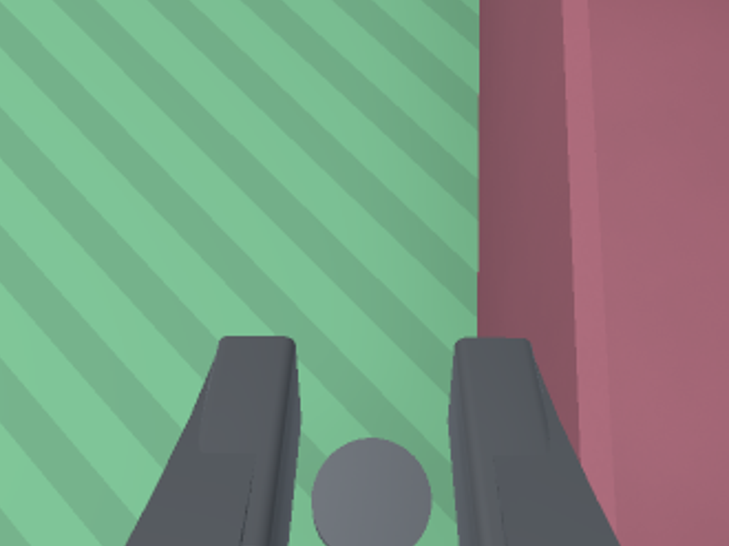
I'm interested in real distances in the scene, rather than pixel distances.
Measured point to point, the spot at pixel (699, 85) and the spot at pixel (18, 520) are 22.5 centimetres apart.
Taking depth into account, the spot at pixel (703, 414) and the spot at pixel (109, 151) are 17.8 centimetres apart.
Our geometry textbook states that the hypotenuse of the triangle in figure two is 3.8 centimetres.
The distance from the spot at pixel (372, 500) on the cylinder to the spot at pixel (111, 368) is 8.8 centimetres.
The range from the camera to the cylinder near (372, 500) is 14.7 centimetres.
